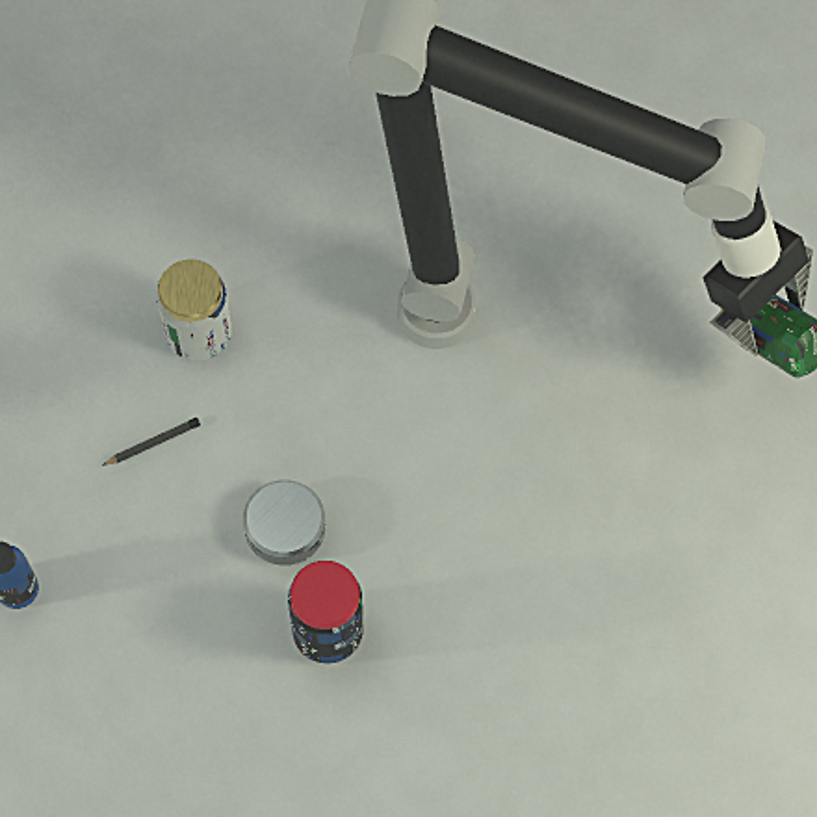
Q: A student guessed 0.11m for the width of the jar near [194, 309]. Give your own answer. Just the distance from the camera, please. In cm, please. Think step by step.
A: Actual size ≈ 6.9 cm
Opposite edges: (162, 316), (227, 303)
Size in the image = √((227 − 162)² + (316 − 303)²) = 66 px
Focal length ≈ 2020 px
Depth = focal length × actual size ÷ size in the image = 2020 × 6.9 ÷ 66 = 211.2 cm
